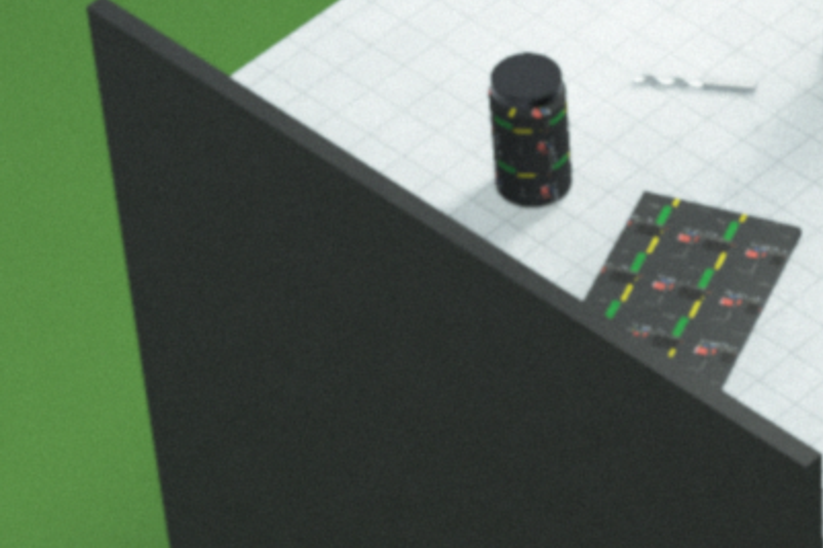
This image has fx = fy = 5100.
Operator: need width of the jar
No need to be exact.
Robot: approx. 7 cm
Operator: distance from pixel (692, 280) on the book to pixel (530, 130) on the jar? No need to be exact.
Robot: approx. 19 cm
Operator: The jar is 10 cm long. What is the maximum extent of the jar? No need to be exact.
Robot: 10 cm
